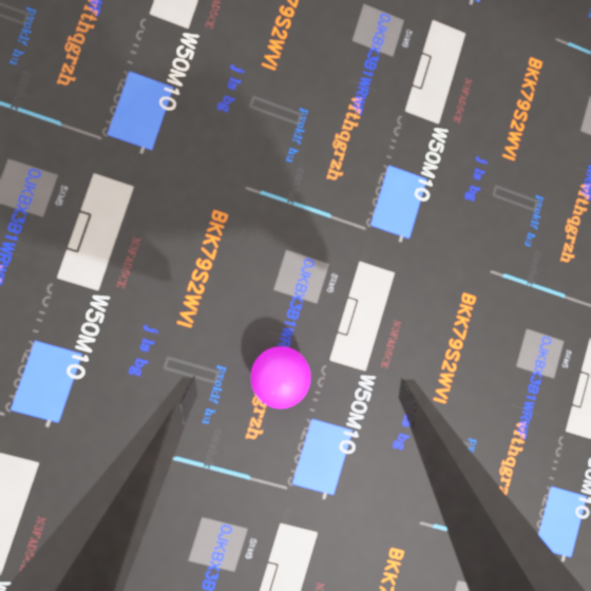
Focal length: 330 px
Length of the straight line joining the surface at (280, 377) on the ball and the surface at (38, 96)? approximately 10in
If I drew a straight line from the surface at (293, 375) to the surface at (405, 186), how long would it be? approximately 6.6in
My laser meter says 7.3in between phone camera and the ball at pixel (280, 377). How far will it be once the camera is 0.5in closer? 6.8in
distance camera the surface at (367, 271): approximately 9in
